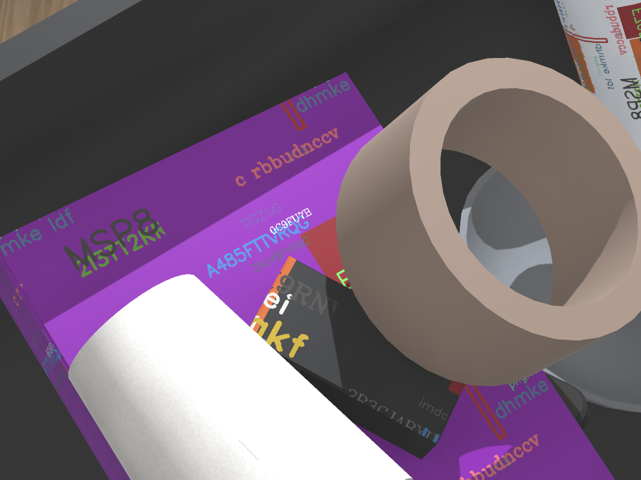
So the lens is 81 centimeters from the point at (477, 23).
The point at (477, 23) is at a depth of 81 centimeters.
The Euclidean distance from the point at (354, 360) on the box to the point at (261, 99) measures 21 centimeters.
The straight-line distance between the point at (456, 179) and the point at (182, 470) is 30 centimeters.
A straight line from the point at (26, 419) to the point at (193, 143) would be 15 centimeters long.
